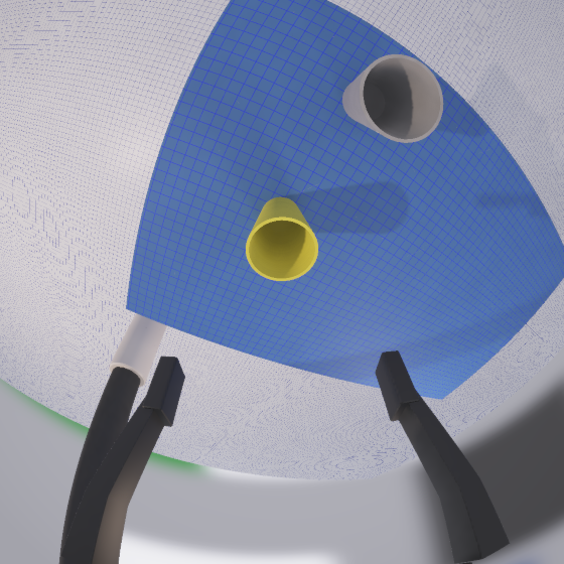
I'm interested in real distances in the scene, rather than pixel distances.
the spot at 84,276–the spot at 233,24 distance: 175.7 centimeters
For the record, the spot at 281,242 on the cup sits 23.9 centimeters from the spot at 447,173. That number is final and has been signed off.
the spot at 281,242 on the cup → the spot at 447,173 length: 23.9 centimeters
